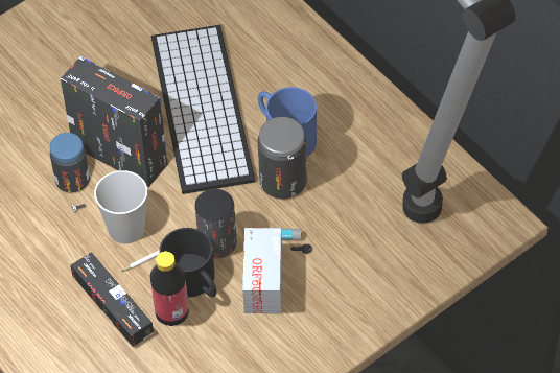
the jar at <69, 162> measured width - 6 cm
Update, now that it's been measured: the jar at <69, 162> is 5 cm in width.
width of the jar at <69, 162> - 5 cm
